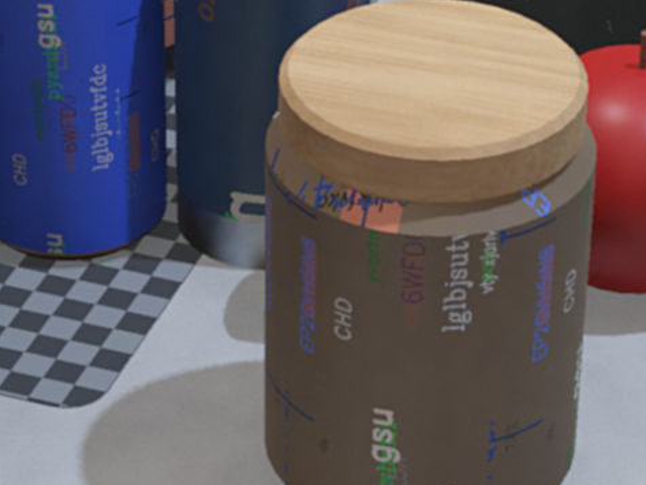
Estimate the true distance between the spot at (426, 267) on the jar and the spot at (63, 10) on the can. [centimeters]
14.9 cm
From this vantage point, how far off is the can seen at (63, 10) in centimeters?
84.3 cm
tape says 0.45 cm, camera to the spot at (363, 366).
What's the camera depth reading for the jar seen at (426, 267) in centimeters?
74.2 cm
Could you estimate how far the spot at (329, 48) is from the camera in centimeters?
76.6 cm
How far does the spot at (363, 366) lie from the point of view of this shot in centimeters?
I think there's been a mix-up: it looks like 76.1 cm, not 0.45 cm.
